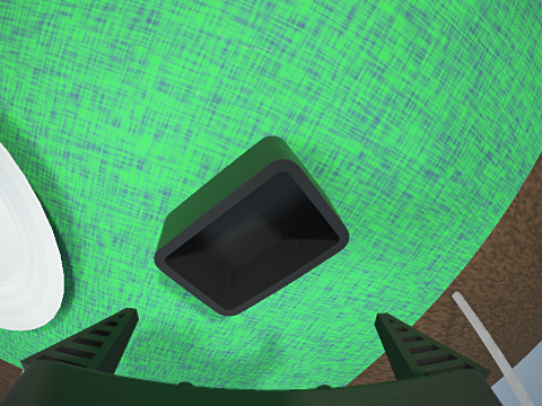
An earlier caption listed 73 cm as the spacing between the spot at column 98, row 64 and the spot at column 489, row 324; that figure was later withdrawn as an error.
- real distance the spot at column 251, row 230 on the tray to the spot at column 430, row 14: 19.7 cm.
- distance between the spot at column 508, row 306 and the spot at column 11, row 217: 272.1 cm.
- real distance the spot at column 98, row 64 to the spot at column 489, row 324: 269.7 cm.
